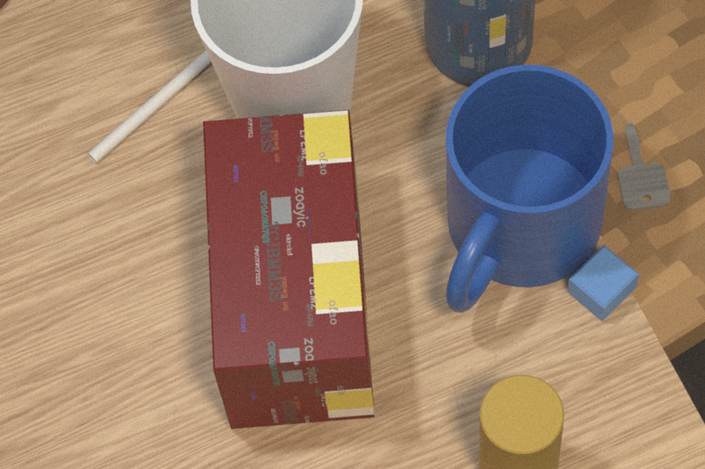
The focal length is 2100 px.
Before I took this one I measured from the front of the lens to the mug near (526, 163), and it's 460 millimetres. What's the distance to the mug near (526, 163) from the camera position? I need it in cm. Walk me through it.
Distance from the camera ≈ 46.0 cm (from the question)
Answer: 46.0 cm
